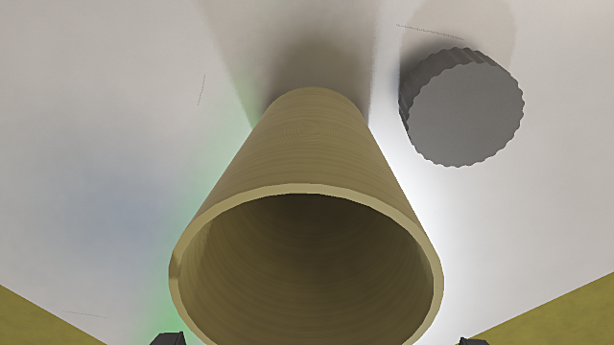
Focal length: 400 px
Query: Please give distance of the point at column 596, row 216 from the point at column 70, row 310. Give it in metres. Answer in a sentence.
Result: A straight line from the point at column 596, row 216 to the point at column 70, row 310 would be 0.364 m long.
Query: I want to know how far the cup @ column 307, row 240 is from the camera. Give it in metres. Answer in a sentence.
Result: The depth of the cup @ column 307, row 240 is 0.194 m.
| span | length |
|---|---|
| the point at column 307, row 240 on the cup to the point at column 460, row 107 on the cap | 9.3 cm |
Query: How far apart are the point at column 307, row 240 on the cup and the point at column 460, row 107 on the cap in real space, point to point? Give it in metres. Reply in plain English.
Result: Straight-line distance, the point at column 307, row 240 on the cup to the point at column 460, row 107 on the cap: 0.093 m.
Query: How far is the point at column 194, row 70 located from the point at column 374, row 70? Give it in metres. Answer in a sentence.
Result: The straight-line distance between the point at column 194, row 70 and the point at column 374, row 70 is 0.089 m.
